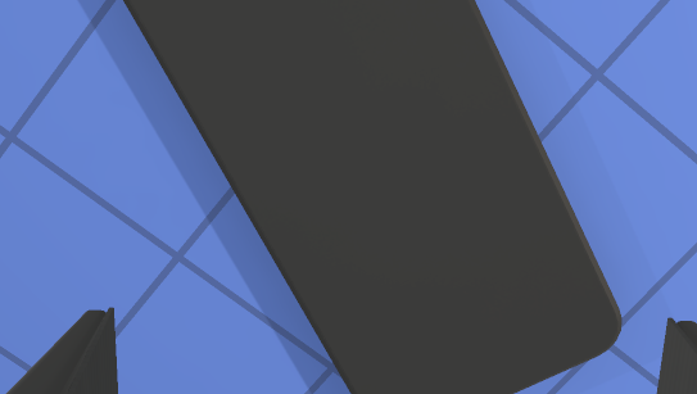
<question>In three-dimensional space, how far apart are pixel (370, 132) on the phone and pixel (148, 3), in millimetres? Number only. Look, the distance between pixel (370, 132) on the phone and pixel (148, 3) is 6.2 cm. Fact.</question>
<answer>62</answer>
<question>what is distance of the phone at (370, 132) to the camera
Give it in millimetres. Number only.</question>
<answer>230</answer>
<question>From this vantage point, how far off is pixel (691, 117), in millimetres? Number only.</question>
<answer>240</answer>
